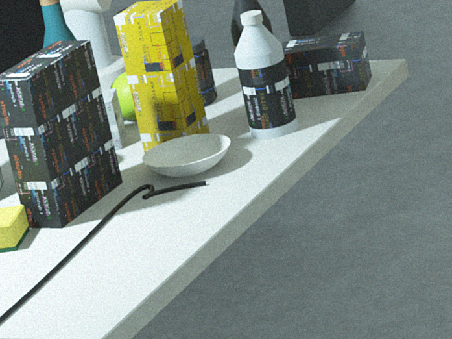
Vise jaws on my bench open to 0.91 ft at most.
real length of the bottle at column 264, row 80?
It's about 0.6 ft long.

